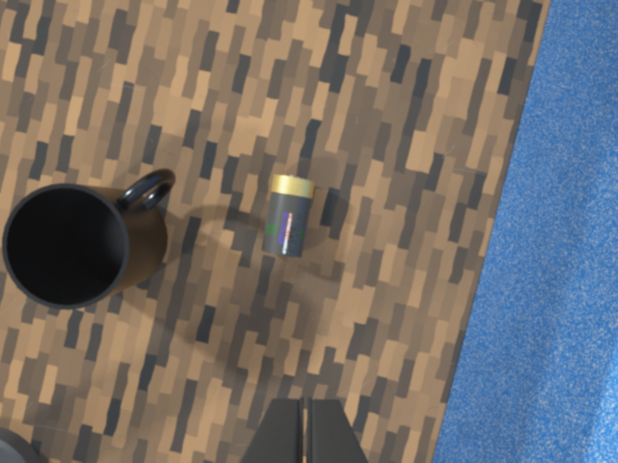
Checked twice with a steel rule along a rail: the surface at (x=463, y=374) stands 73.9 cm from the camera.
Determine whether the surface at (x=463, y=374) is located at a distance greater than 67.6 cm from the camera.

Yes.

